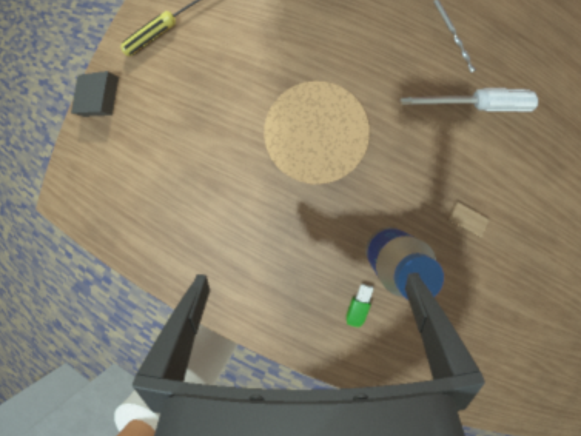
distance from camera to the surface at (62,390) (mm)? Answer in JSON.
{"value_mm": 1238}

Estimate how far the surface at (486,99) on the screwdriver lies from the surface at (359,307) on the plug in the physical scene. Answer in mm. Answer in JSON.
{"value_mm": 231}

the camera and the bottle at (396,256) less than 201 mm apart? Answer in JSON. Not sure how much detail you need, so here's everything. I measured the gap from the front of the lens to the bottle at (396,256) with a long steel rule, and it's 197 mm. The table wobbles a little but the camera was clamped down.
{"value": true}

